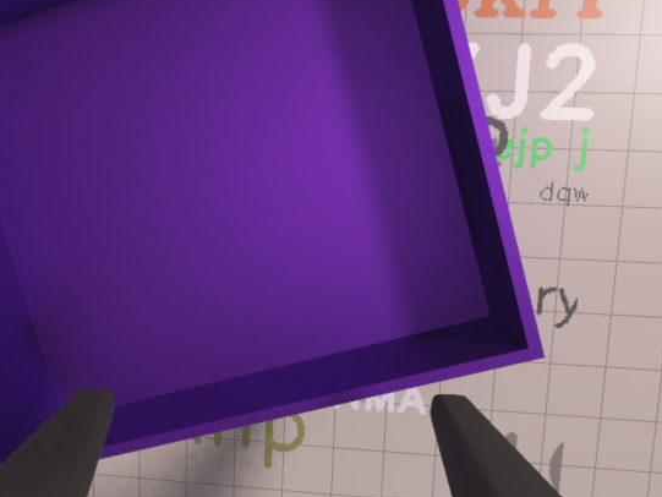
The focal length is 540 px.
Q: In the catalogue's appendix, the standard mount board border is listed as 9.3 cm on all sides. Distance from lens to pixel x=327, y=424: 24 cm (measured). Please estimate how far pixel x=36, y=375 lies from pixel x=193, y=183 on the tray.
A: Around 10.8 cm
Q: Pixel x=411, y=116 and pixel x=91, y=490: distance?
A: Around 22 cm
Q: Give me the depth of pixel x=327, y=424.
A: 24 cm
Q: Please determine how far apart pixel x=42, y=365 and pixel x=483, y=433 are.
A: Around 19.1 cm
